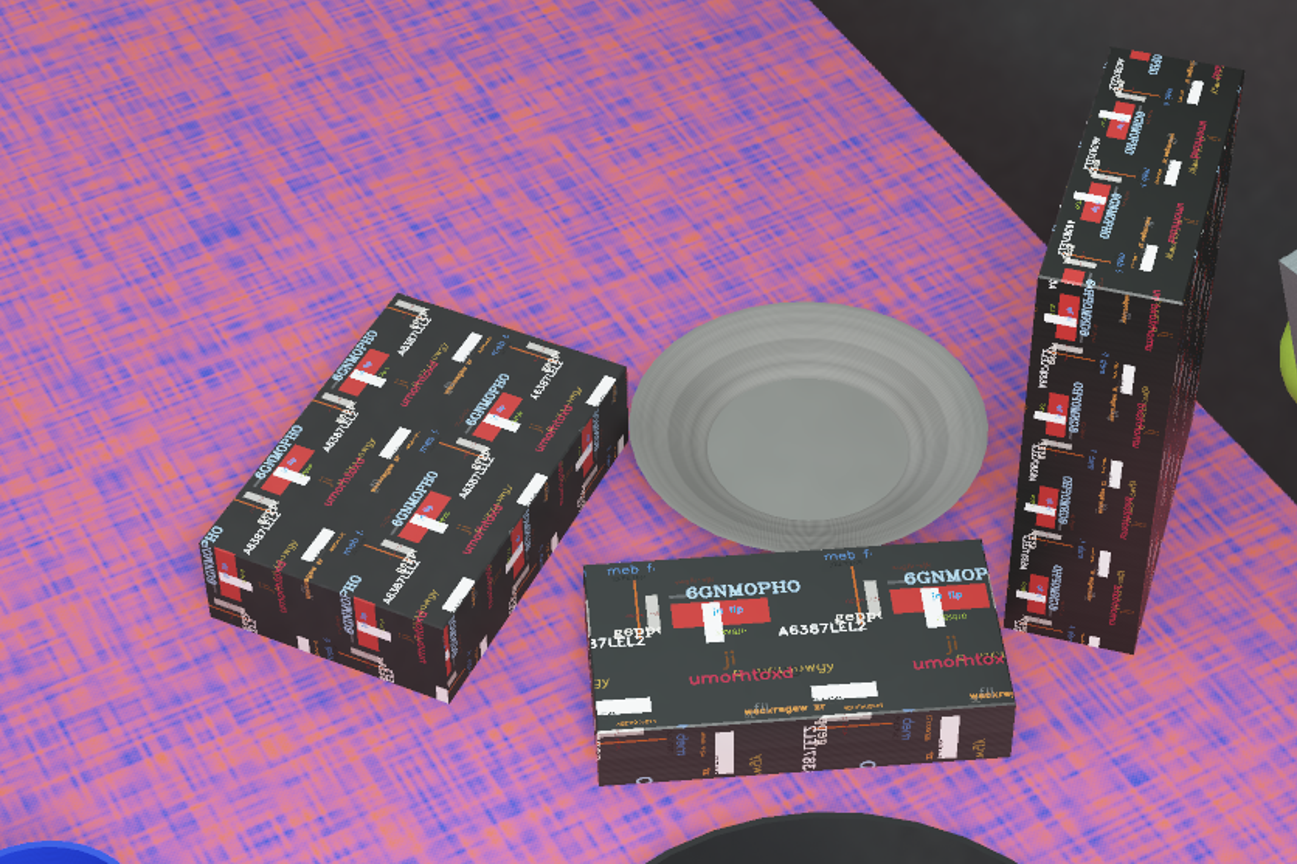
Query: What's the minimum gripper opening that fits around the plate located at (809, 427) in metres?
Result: 0.17 m.
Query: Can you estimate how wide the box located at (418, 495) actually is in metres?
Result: 0.13 m.
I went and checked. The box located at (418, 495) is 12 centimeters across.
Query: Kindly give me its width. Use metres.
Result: 0.12 m.
